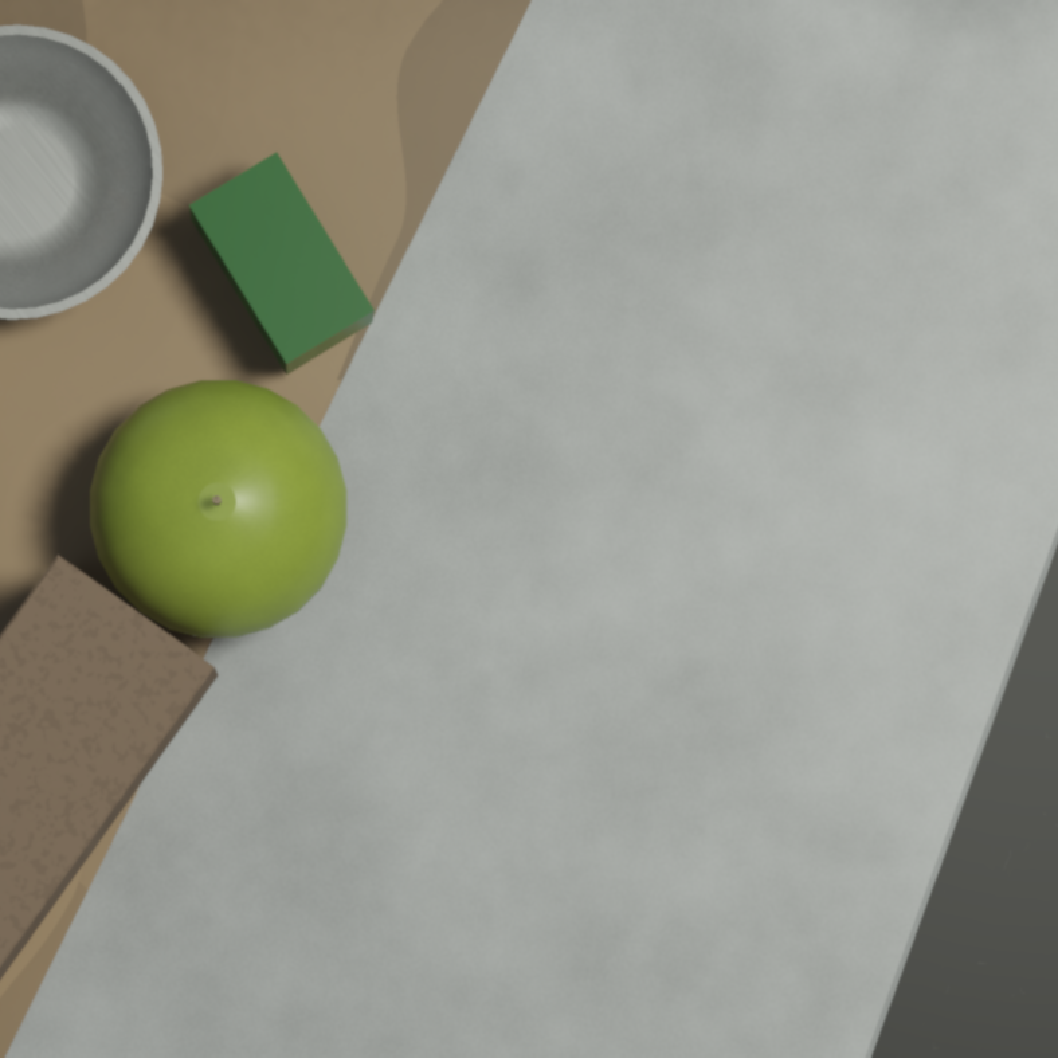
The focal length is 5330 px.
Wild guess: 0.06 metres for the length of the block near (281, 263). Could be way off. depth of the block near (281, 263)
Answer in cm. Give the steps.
Actual size ≈ 6.1 cm
Opposite edges: (231, 180), (332, 345)
Size in the image = √((332 − 231)² + (345 − 180)²) = 193 px
Depth = focal length × actual size / size in the image = 5330 × 6.1 / 193 = 168.5 cm
